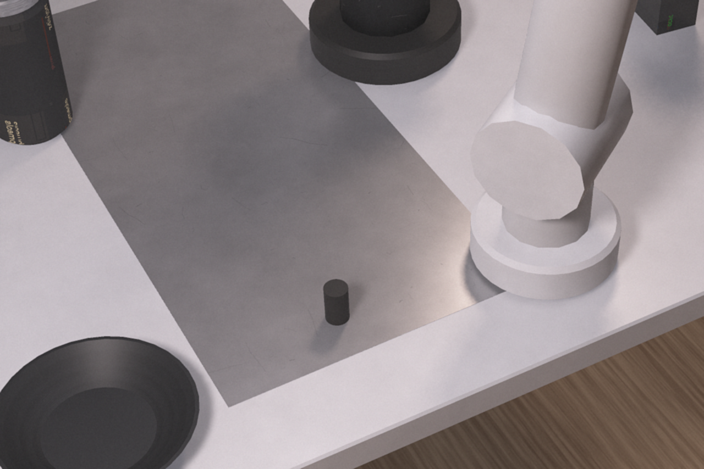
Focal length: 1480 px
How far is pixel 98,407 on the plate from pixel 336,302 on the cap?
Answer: roughly 18.9 cm
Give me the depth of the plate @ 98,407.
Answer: roughly 105.9 cm
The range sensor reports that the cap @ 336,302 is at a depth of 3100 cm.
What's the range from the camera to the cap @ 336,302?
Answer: I think there's been a mix-up: it looks like 109.6 cm, not 3100 cm.
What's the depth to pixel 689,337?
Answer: roughly 195.7 cm
